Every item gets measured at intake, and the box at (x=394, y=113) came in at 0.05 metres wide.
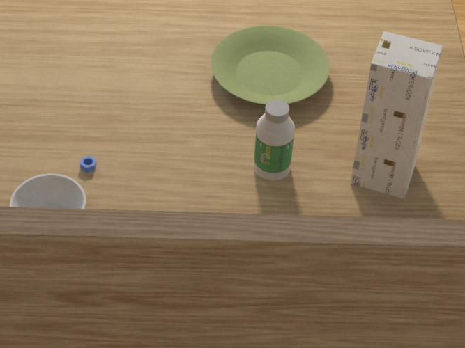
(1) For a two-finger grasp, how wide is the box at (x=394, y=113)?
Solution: 0.05 metres
